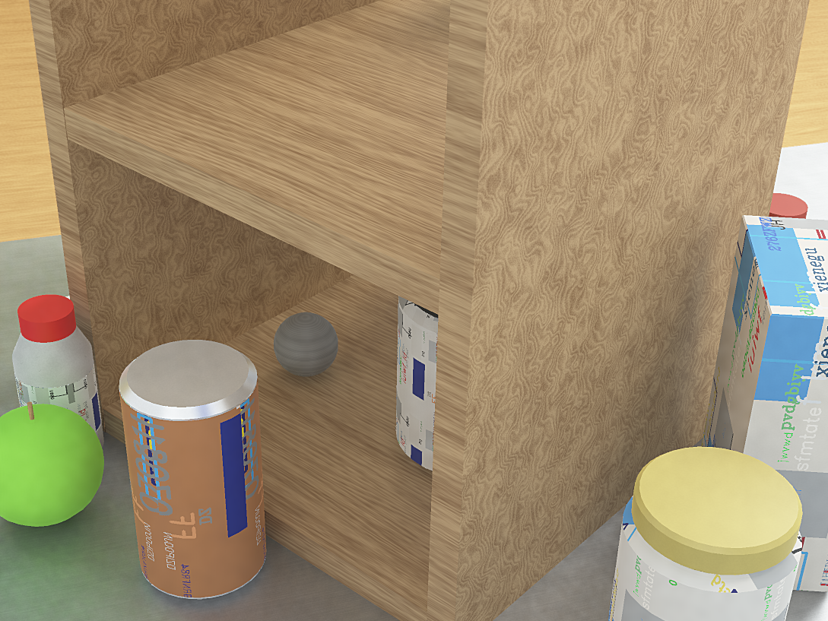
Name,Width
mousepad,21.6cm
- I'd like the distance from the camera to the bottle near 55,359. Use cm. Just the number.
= 73.5
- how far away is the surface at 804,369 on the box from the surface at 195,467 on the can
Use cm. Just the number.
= 29.3
